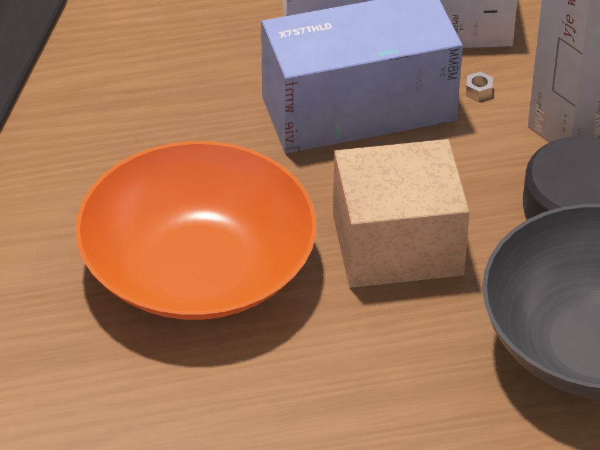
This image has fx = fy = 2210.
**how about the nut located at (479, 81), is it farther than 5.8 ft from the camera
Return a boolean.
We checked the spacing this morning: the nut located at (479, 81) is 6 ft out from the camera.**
True

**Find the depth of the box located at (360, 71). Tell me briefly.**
The depth is 5.7 ft.

